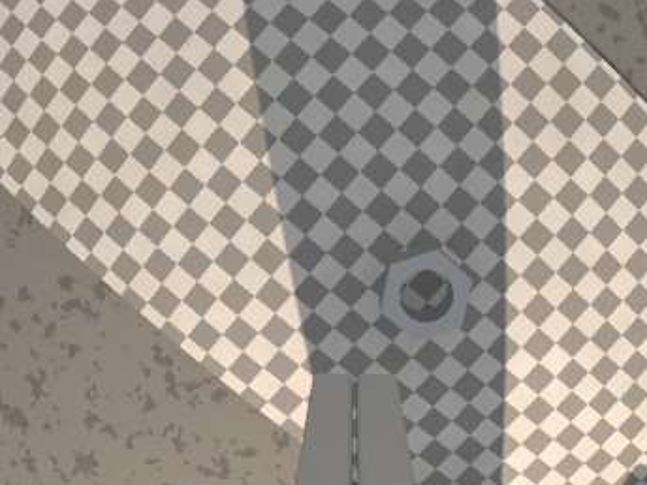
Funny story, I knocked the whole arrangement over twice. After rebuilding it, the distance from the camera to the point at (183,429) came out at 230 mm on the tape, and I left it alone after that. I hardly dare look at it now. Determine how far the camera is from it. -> 230 mm
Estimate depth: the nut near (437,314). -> 205 mm
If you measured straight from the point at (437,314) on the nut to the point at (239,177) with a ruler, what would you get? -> 83 mm
